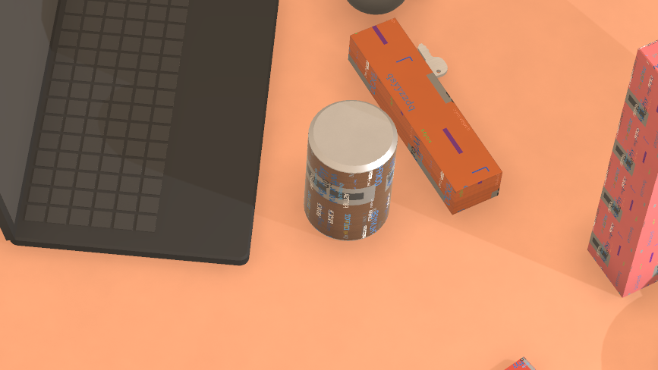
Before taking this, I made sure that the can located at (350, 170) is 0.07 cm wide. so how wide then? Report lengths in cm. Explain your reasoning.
0.07 cm can't be right, so I'll go by the picture.
Depth ≈ 182.7 cm
Edge pixels: (305, 167), (393, 173)
Size in the image = √((393 - 305)² + (173 - 167)²) = 88 px
Focal length ≈ 2210 px
True size = depth · size in the image / focal length = 182.7 · 88 / 2210 = 7.3 cm
